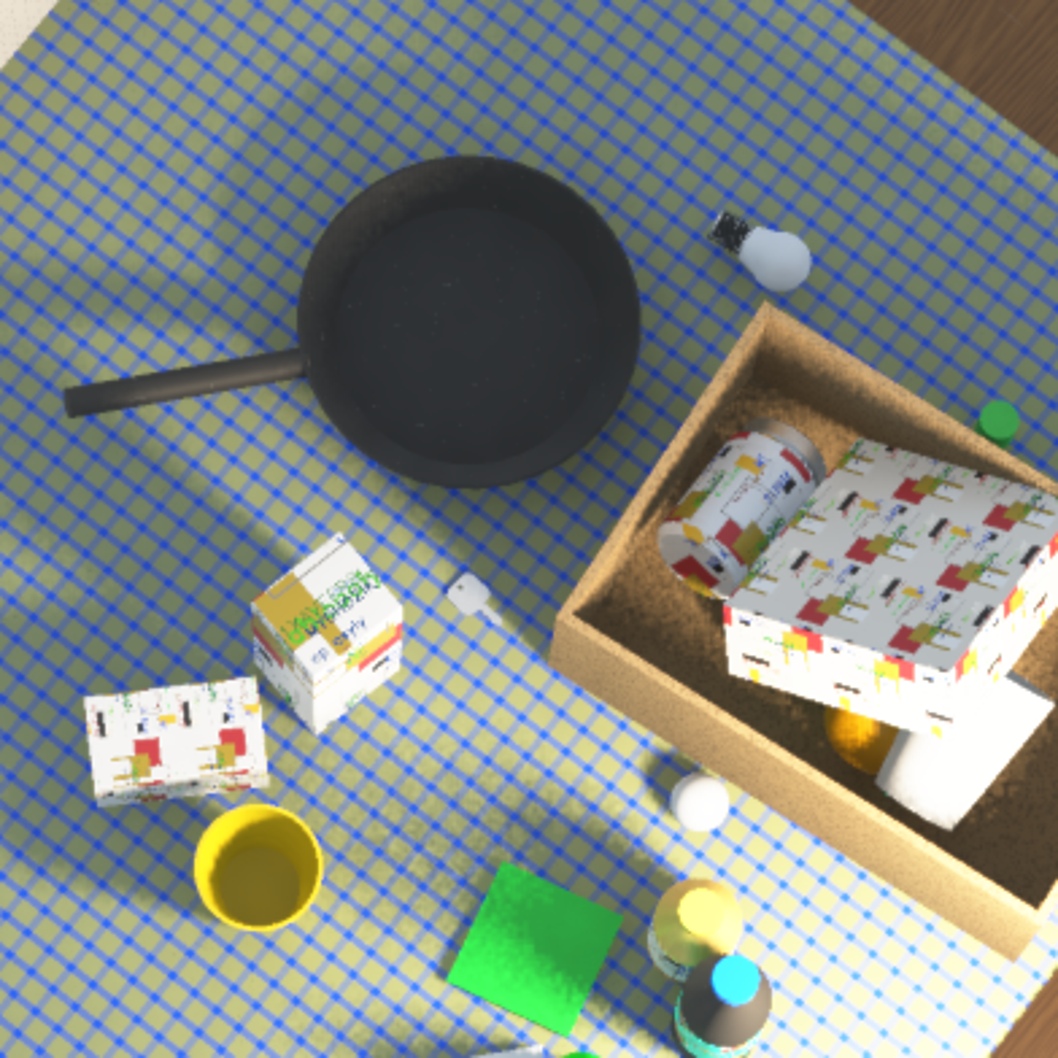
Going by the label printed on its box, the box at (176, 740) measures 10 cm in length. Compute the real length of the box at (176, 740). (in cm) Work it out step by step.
True size = 10.0 cm (your figure)
Answer: 10.0 cm
